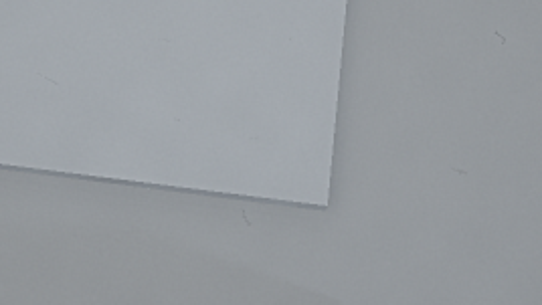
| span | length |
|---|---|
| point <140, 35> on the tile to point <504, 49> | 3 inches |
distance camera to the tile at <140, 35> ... 7 inches
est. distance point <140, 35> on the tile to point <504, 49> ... 3 inches
